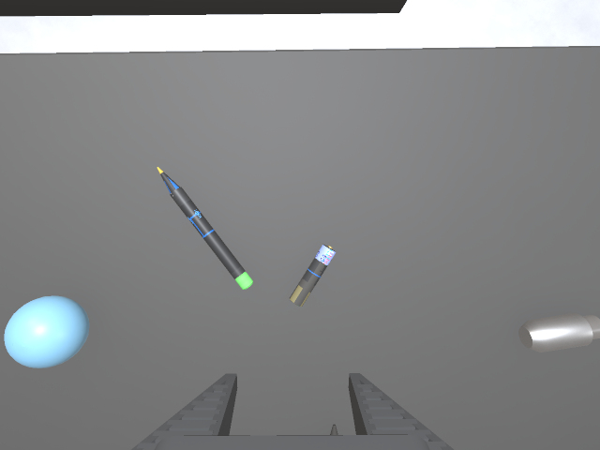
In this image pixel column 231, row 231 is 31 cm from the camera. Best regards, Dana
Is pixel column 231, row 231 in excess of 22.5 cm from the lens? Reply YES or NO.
YES.

